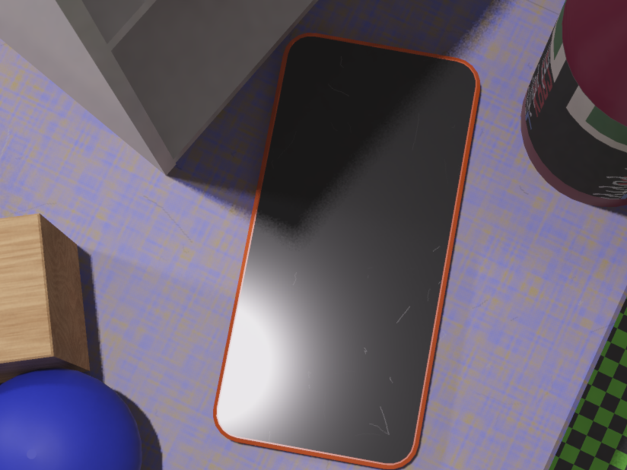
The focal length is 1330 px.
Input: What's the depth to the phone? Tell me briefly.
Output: Close to 497 millimeters.
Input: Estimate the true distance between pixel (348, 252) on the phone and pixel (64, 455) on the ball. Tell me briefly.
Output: I'd say 130 millimeters.
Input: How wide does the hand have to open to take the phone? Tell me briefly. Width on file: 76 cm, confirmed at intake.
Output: I think there's been a mix-up: it looks like 76 millimeters, not 76 cm.
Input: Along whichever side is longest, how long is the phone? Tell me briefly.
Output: Roughly 158 millimeters.
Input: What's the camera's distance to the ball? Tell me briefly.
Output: Depth: 434 millimeters.
